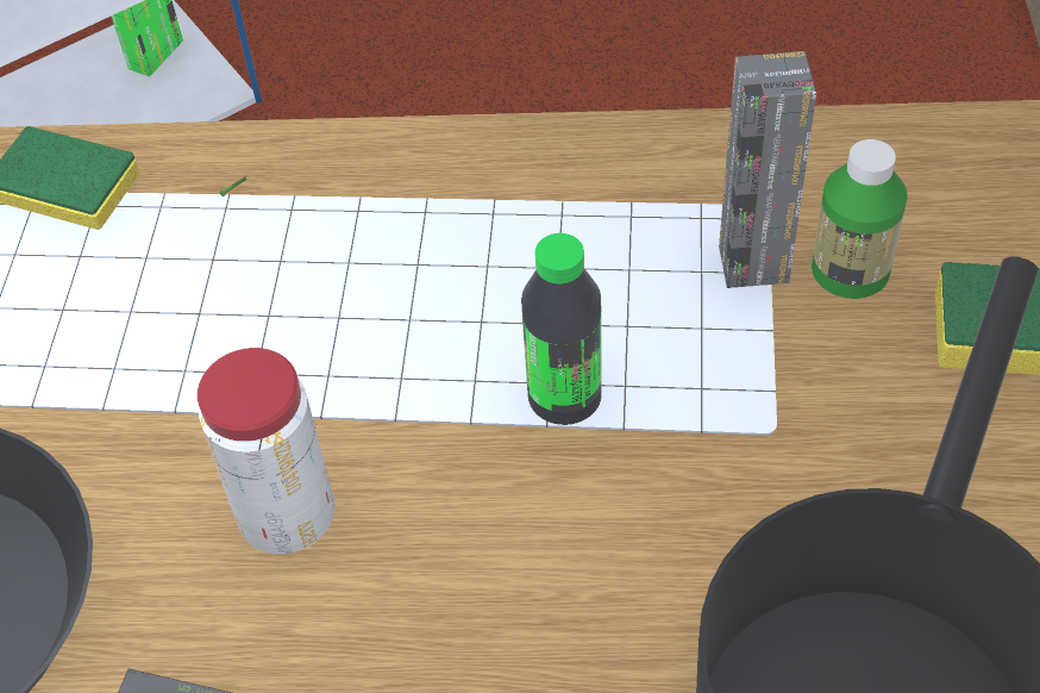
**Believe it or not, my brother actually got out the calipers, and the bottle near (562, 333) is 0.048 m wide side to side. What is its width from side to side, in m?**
0.048

